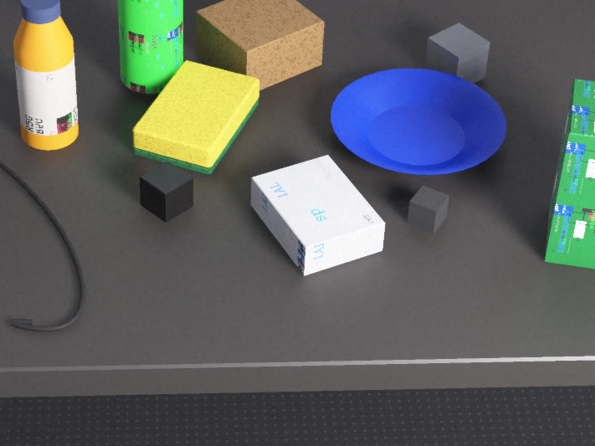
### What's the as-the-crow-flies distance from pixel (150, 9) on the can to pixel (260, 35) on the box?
104 mm

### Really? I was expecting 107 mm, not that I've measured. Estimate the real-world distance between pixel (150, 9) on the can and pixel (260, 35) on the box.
104 mm

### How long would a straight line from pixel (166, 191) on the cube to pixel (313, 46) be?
233 mm

